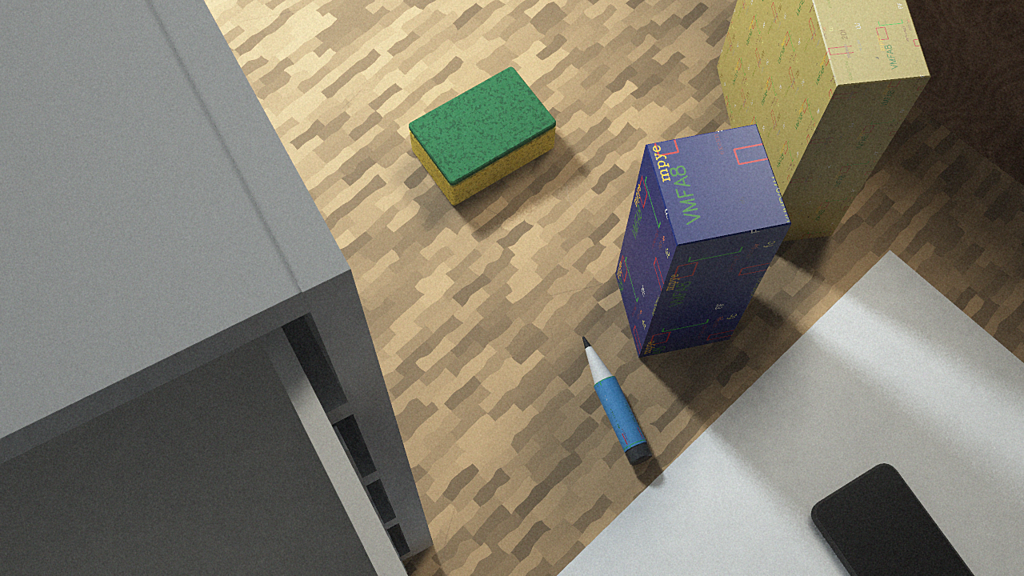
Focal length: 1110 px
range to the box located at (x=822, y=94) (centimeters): 69
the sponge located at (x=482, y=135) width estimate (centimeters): 7.2
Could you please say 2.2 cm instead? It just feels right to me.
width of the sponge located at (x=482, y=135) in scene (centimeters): 7.2
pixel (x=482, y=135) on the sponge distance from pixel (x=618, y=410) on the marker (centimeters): 23.5
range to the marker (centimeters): 79.3
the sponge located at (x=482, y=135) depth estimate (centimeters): 85.6
